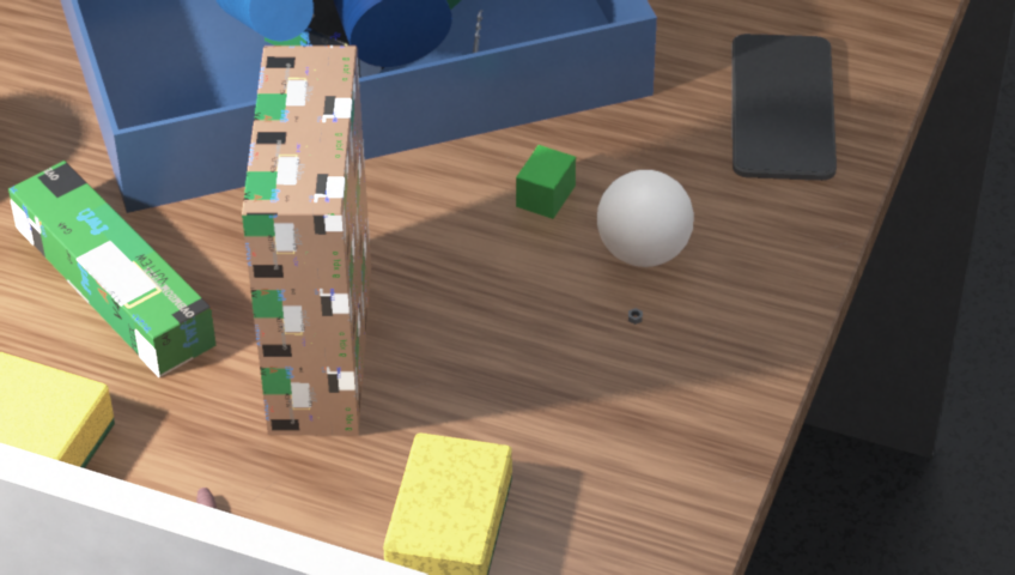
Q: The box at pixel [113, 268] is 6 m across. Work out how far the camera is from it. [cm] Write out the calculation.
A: 6 m can't be right, so I'll go by the picture.
Physical size: about 5.7 cm
Edges: (82, 295), (142, 238)
Size in the image = sqrt((142 - 82)^2 + (295 - 238)^2) = 83 px
Focal length: about 2420 px
Distance = focal length * physical size / size in the image = 2420 * 5.7 / 83 = 166.2 cm
